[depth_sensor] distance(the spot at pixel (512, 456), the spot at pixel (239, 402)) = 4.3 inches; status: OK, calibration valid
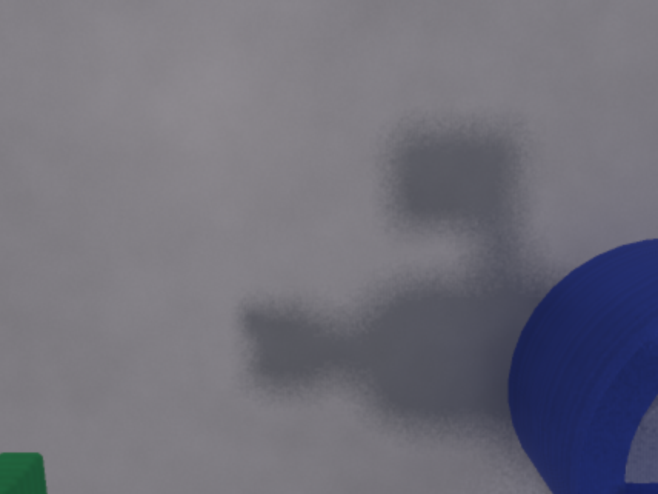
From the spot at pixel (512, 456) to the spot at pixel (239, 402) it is 4.3 inches.
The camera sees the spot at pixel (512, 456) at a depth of 7.9 inches.
